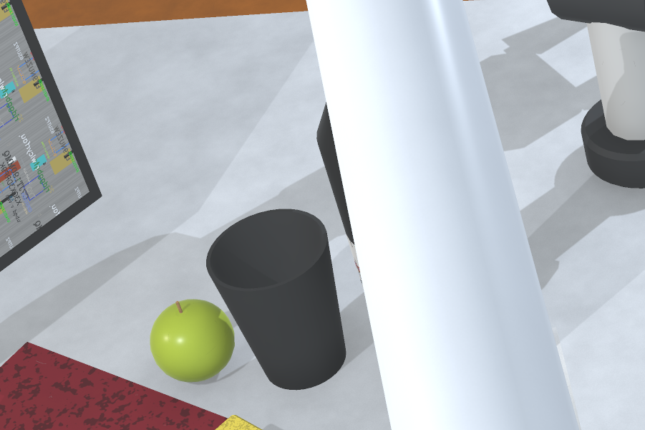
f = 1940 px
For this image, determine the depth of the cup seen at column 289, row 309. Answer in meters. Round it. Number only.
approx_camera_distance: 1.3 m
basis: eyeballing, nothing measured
1.4
